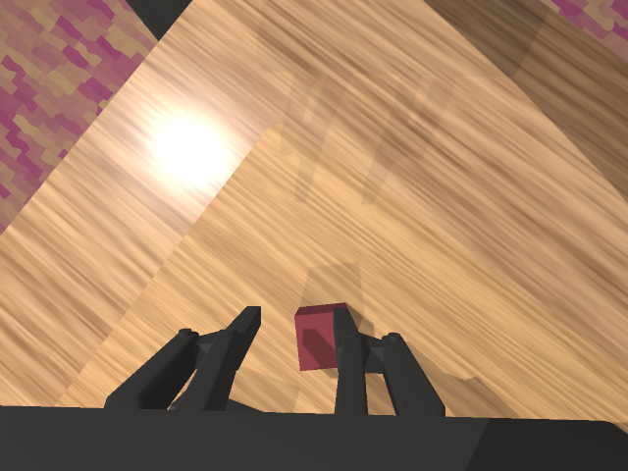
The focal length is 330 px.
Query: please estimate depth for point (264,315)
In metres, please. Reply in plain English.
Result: Seen from the camera, point (264,315) lies at a depth of 0.235 meters.
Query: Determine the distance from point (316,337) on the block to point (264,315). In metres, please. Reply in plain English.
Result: The distance from point (316,337) on the block to point (264,315) is 0.051 meters.
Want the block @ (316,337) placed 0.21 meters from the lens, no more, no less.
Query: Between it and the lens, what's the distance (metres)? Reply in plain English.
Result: The distance between the lens and the block @ (316,337) is 0.2 meters.
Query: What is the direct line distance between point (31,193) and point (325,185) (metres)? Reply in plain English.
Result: Taking depth into account, point (31,193) and point (325,185) are 1.428 meters apart.
